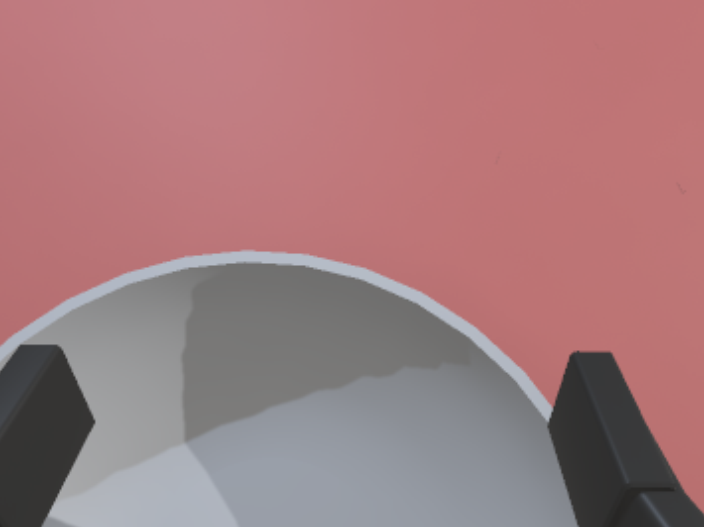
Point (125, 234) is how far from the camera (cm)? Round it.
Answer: 19 cm
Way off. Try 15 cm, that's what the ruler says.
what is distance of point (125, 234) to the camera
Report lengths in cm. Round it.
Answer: 15 cm
